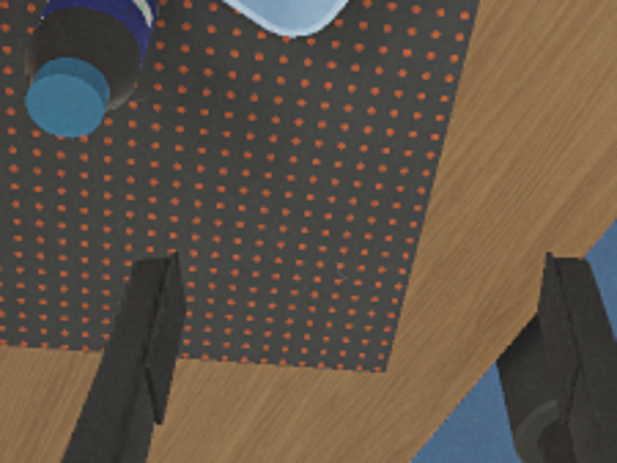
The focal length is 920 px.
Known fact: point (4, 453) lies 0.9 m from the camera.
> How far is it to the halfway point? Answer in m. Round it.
0.45 m
